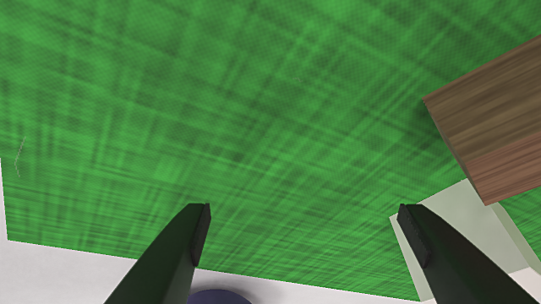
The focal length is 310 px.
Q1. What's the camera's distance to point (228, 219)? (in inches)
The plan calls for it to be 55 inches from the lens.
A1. Measured from the camera, point (228, 219) is 7 inches away.

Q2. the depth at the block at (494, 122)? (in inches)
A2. The camera depth at the block at (494, 122) is 3.9 inches.

